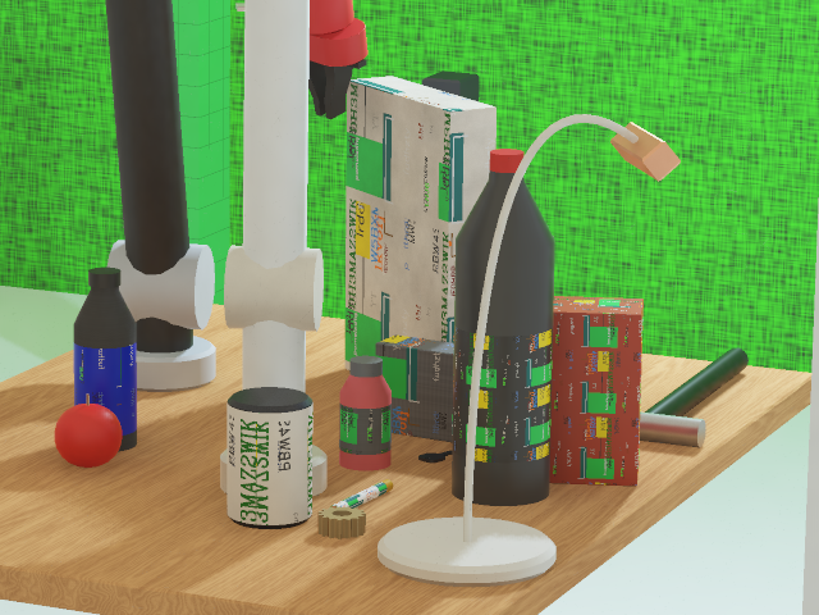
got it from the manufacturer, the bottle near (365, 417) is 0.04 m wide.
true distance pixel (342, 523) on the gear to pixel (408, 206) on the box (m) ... 0.44
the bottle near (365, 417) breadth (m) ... 0.04
